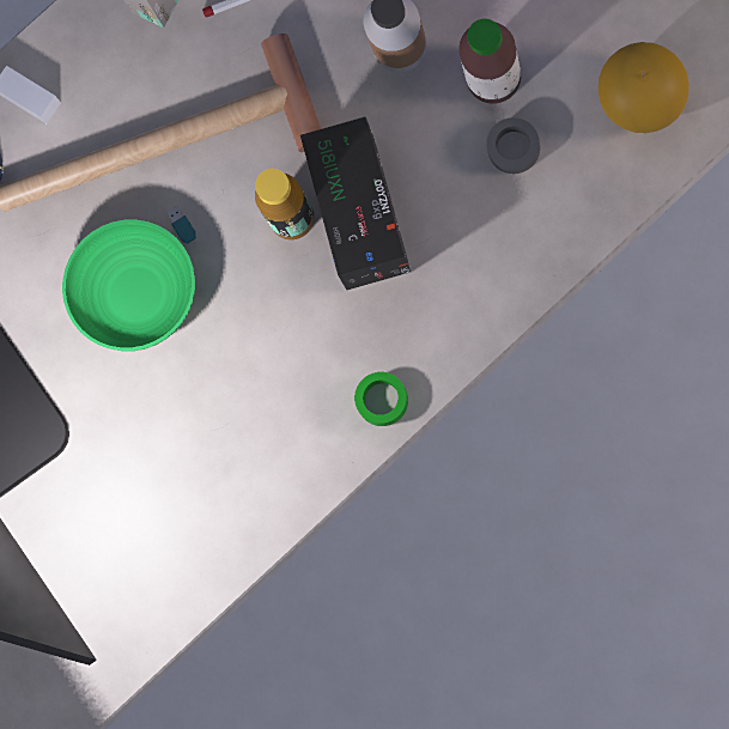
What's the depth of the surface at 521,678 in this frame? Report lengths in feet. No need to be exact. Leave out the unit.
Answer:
11
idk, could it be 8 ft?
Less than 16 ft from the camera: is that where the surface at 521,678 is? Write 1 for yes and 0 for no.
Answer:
1
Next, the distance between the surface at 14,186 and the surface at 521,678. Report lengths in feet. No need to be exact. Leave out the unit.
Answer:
4
